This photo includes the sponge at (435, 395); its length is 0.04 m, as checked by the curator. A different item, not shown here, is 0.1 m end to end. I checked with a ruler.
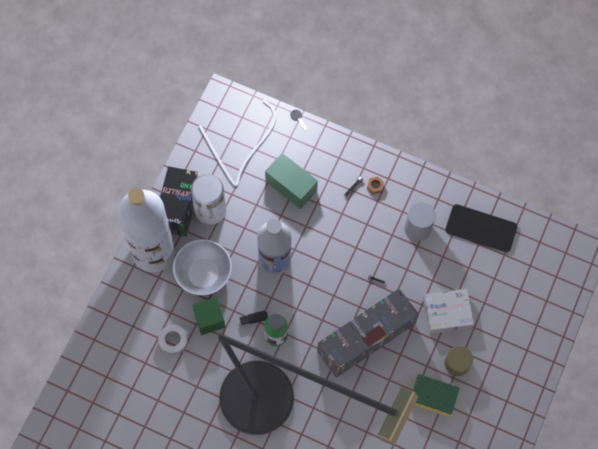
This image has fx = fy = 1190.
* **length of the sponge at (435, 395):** 0.04 m
